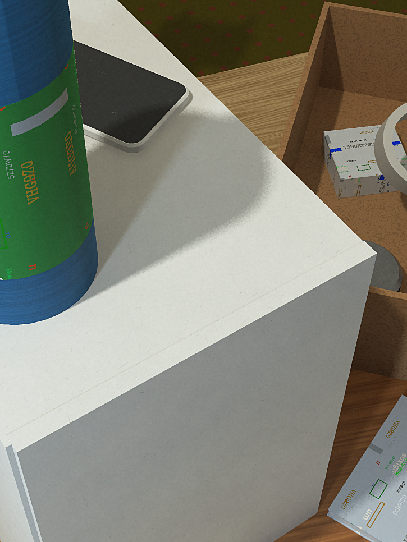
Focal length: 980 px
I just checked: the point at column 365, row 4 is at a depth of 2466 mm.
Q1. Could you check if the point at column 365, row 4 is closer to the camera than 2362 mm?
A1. No.

